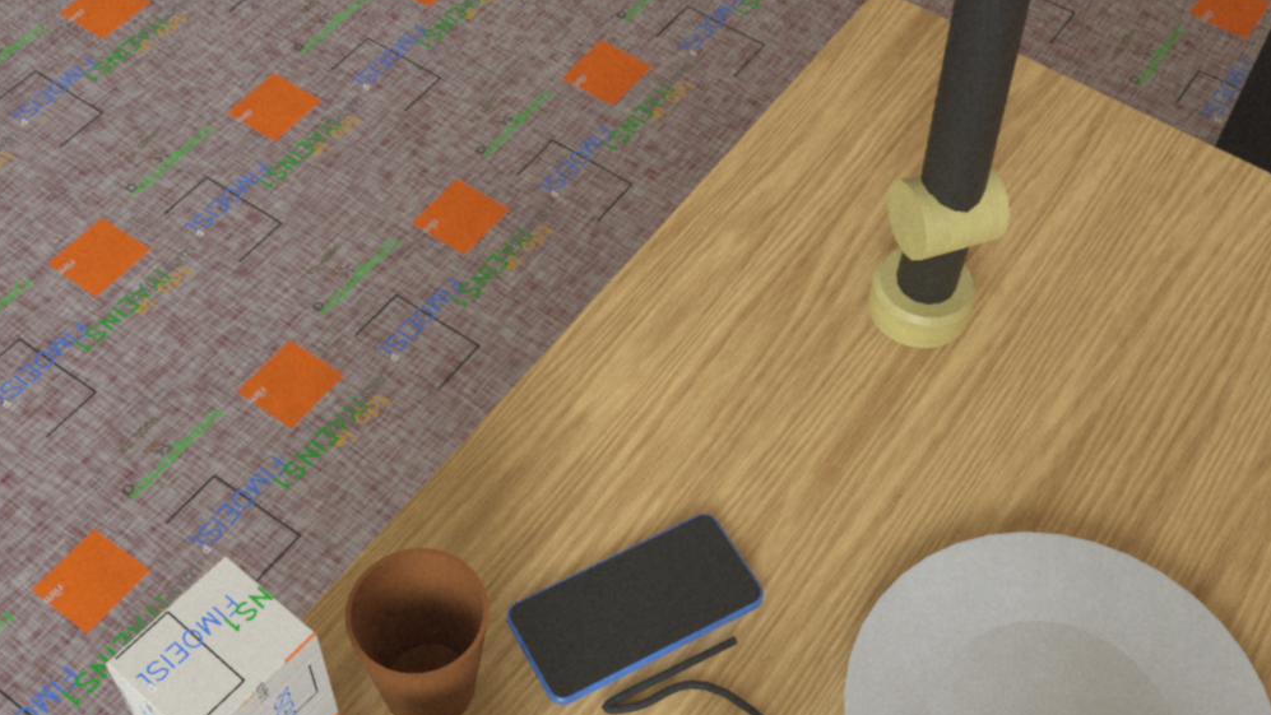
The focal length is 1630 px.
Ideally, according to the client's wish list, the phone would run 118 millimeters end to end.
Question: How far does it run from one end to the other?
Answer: The true length of the phone, not its pixel size, is 152 millimeters.

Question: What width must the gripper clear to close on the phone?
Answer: In reality, the phone is 73 millimeters wide.

